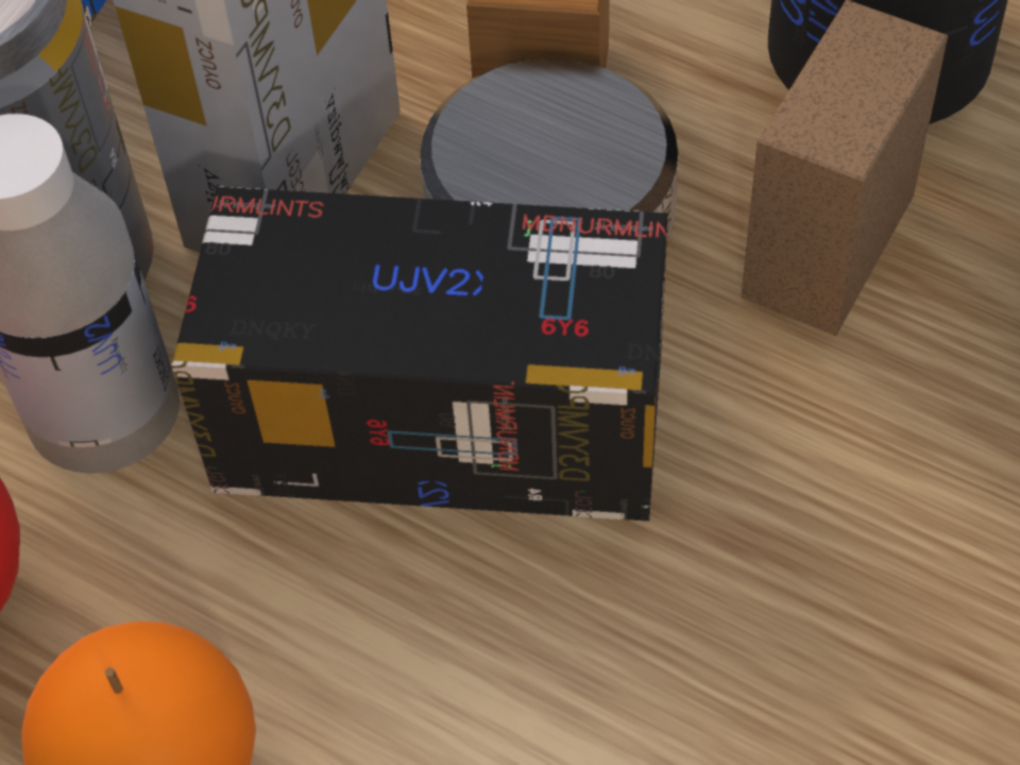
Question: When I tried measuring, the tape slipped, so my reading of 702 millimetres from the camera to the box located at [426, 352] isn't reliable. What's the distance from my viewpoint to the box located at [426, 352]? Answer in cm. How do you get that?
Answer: Physical size: about 13.5 cm
Opposite edges: (178, 335), (659, 367)
Size in the image = sqrt((659 - 178)^2 + (367 - 335)^2) = 482 px
Focal length: about 1870 px
Distance from the camera = focal length * physical size / size in the image = 1870 * 13.5 / 482 = 52.4 cm
